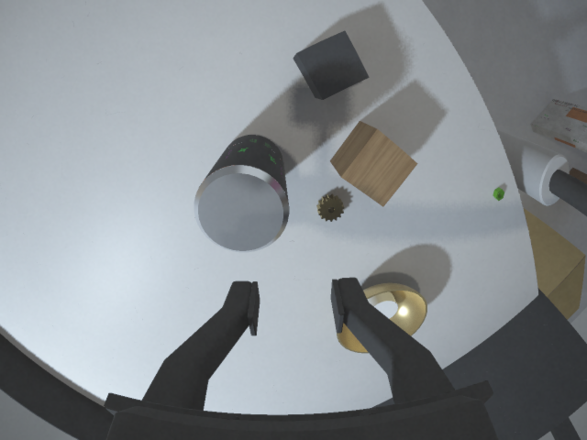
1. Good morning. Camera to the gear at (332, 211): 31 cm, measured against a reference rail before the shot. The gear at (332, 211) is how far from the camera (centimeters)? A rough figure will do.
31 cm
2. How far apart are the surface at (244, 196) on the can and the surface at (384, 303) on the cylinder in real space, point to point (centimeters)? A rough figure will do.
28 cm
